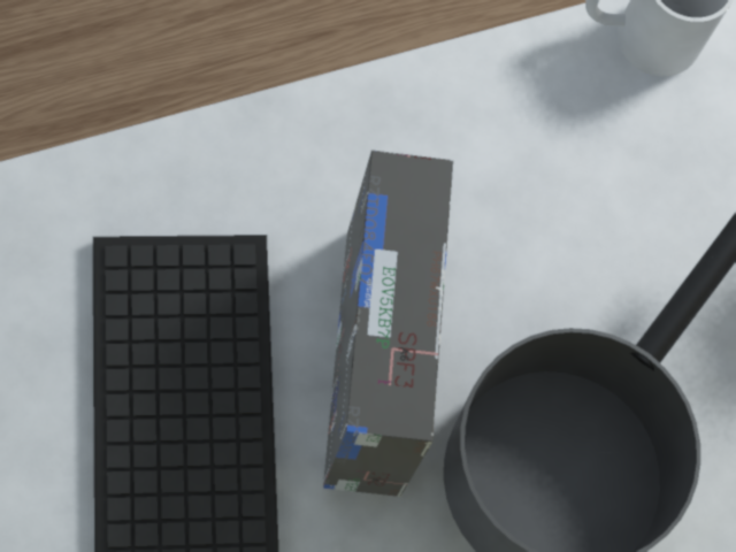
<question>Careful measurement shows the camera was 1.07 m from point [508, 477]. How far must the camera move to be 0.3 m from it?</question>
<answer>0.77 m</answer>
